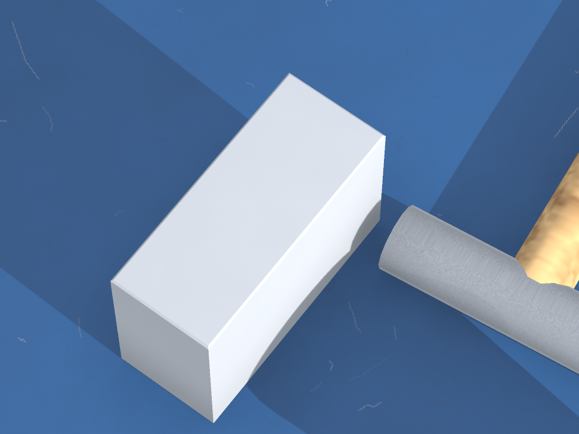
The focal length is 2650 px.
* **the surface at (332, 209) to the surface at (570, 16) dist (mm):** 163
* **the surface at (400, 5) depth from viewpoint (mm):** 1053
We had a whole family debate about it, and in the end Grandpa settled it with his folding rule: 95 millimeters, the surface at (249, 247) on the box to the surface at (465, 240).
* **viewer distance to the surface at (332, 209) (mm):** 942
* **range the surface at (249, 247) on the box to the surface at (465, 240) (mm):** 95
